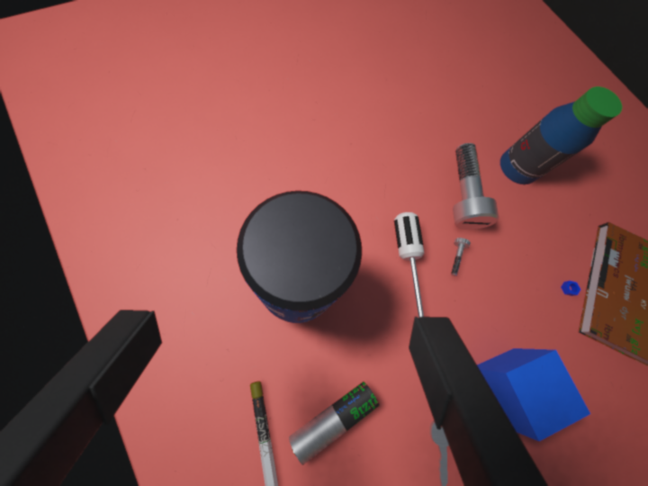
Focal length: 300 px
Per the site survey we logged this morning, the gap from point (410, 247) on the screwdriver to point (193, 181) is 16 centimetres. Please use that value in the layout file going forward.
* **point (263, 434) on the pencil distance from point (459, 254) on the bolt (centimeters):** 16.9
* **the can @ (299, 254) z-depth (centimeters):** 11.6
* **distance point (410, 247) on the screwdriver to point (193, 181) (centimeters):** 16
